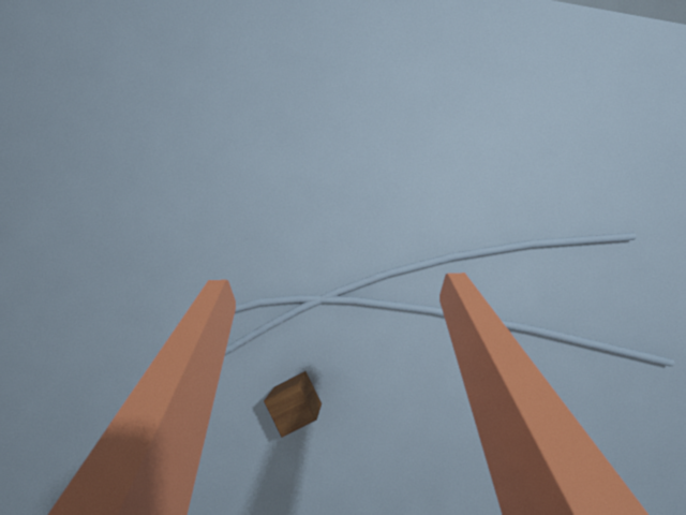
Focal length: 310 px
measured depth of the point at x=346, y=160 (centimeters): 27.5
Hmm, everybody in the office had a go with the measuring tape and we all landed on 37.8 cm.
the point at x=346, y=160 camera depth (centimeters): 37.8
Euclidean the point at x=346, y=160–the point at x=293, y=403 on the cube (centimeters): 28.5
